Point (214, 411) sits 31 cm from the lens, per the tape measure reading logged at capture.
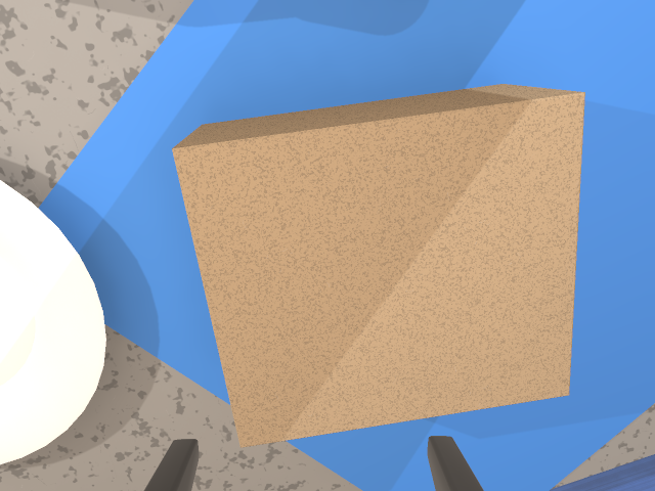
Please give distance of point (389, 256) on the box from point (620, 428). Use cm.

25 cm

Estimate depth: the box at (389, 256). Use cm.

20.1 cm

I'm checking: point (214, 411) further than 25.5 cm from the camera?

Yes

